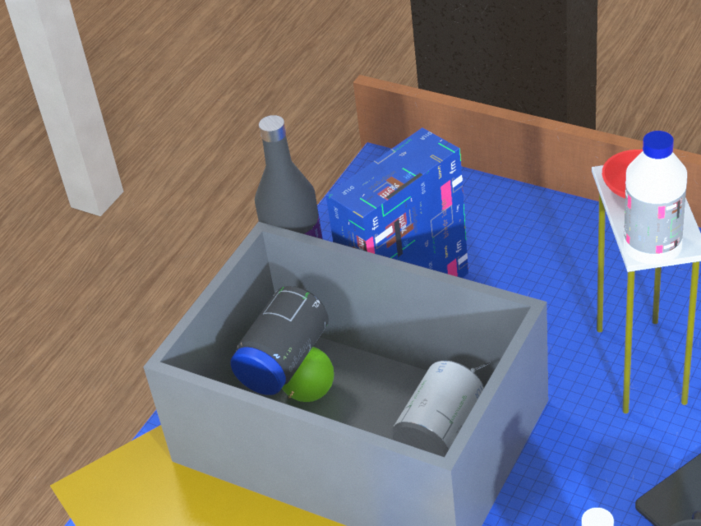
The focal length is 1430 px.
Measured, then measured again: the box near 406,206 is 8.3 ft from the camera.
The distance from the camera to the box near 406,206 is 8.3 ft.
